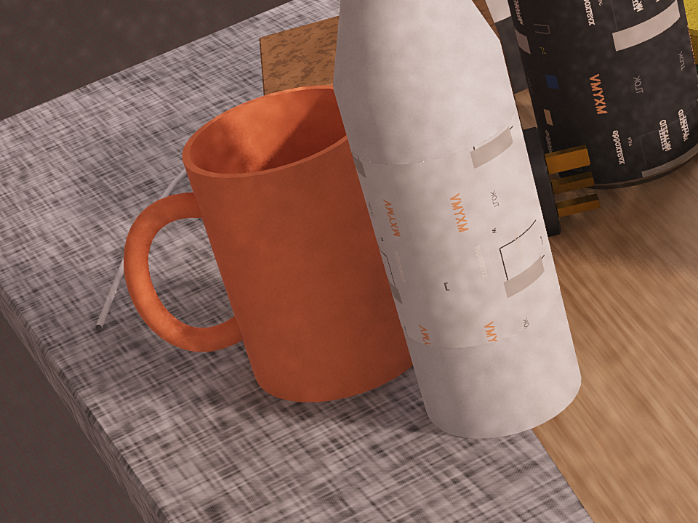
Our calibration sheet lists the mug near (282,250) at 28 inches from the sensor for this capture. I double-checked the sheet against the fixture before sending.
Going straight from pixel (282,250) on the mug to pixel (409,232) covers 2.8 inches.
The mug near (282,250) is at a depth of 28 inches.
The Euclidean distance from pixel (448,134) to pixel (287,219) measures 3.7 inches.
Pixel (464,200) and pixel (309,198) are 3.1 inches apart.
